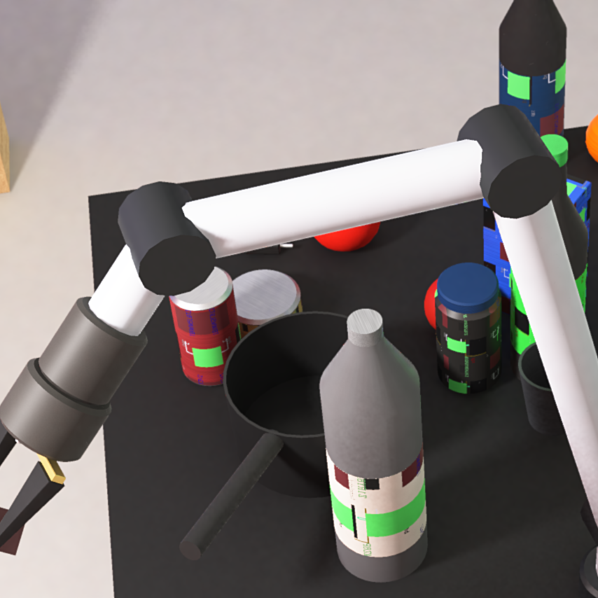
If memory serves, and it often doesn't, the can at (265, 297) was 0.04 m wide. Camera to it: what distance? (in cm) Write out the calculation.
True size: about 7.1 cm
Edges: (237, 308), (295, 283)
Size in the image = sqrt((295 - 237)^2 + (308 - 283)^2) = 63 px
Focal length: about 1770 px
Distance = focal length * true size / size in the image = 1770 * 7.1 / 63 = 199.5 cm
